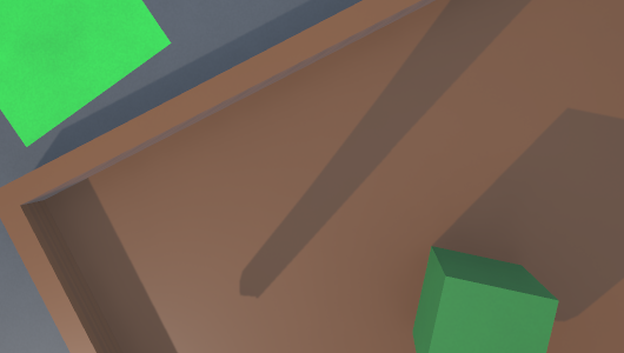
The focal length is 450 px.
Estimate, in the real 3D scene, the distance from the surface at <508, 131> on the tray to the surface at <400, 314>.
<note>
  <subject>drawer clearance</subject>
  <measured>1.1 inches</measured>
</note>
2.6 inches

